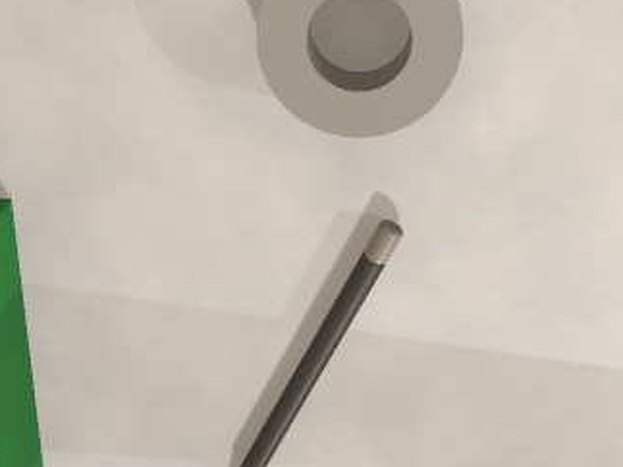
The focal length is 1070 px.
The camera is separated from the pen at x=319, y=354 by 38.9 cm.
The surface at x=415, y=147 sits 36 cm from the camera.
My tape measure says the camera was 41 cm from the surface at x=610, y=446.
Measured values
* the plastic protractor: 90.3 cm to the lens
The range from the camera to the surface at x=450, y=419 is 40.8 cm.
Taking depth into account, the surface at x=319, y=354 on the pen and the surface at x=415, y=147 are 8.4 cm apart.
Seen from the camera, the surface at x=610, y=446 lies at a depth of 41 cm.
